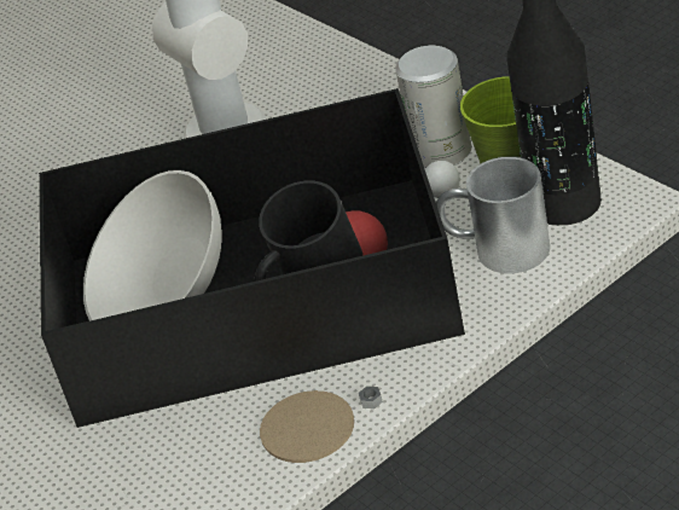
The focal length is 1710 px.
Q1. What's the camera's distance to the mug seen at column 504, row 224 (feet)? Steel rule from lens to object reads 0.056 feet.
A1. Roughly 5.4 feet. The 0.056 feet figure must have the wrong number or unit.

